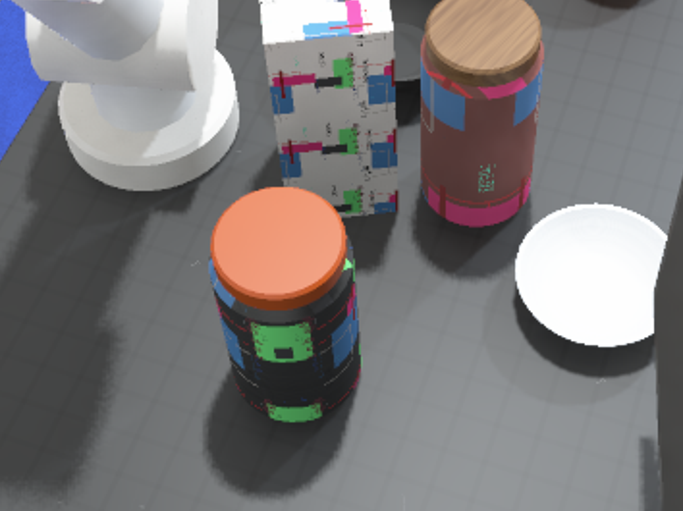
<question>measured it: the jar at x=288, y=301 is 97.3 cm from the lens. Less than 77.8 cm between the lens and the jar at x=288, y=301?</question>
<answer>no</answer>
